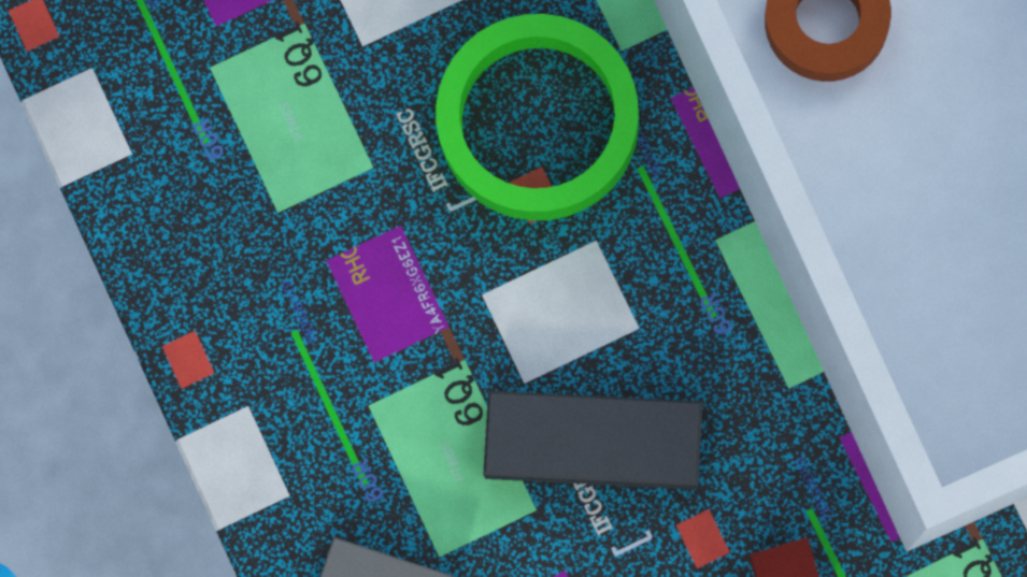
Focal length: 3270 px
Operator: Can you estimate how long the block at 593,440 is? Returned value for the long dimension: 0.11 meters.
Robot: It's 0.11 meters.
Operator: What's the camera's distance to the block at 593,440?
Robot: Depth: 1.67 meters.
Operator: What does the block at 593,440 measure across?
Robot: 0.05 meters wide.
